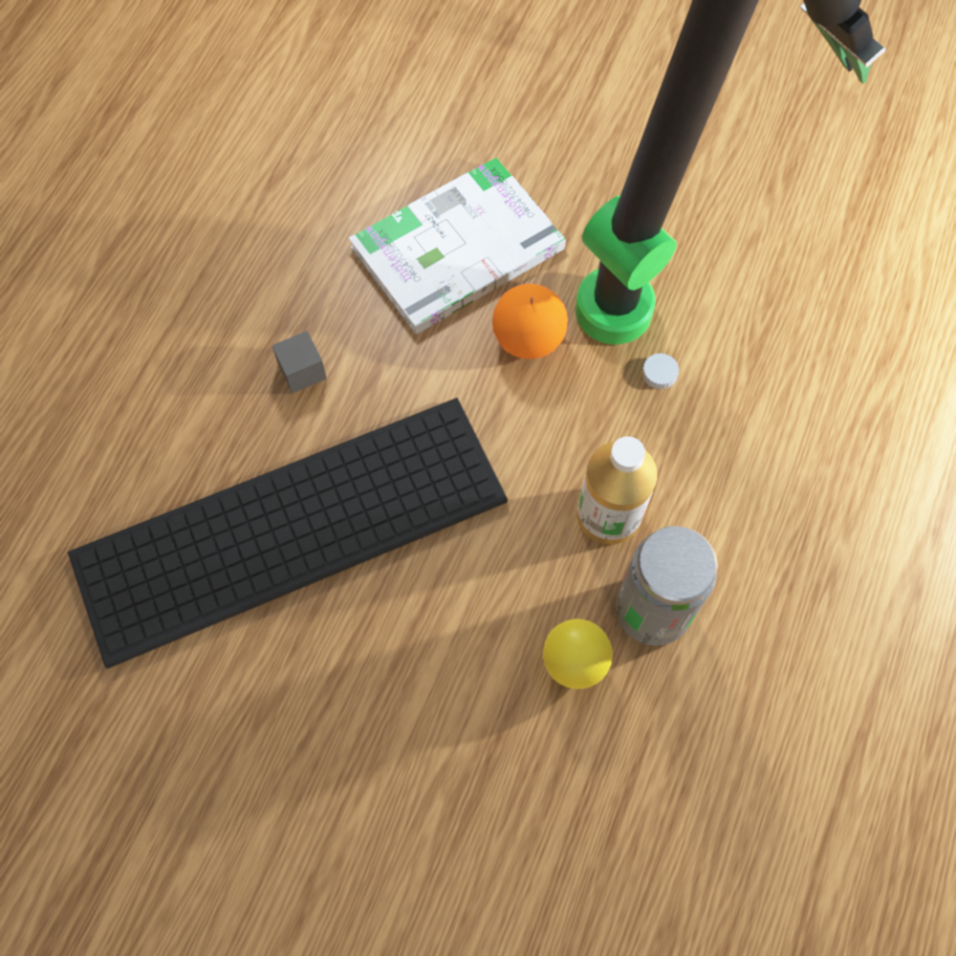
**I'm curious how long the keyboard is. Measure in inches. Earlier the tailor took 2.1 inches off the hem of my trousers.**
17 inches.

